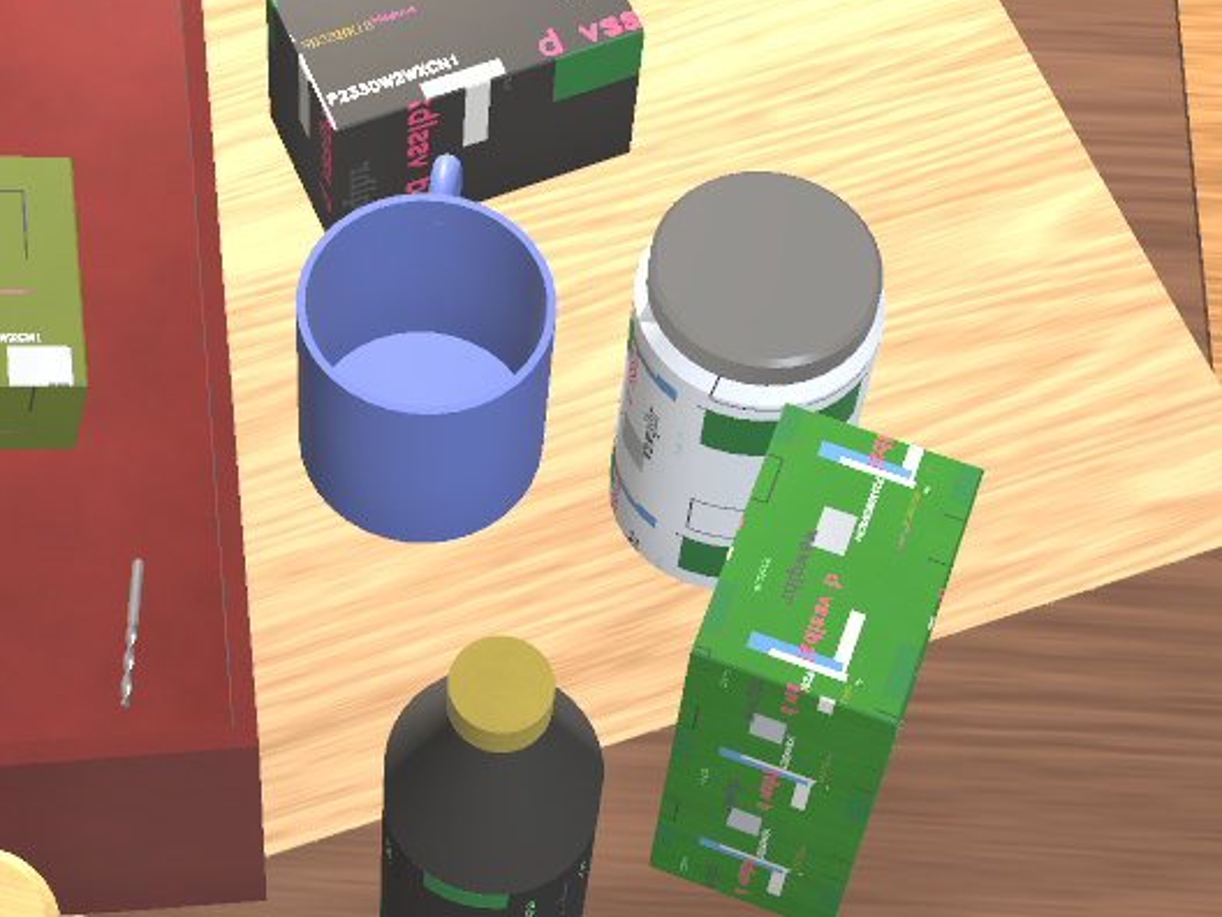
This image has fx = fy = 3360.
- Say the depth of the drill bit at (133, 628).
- 114.6 cm
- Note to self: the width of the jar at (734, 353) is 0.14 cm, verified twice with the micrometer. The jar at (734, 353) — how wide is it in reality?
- 0.14 cm can't be right. It looks like about 7.7 cm.
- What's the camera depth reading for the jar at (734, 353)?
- 103.4 cm
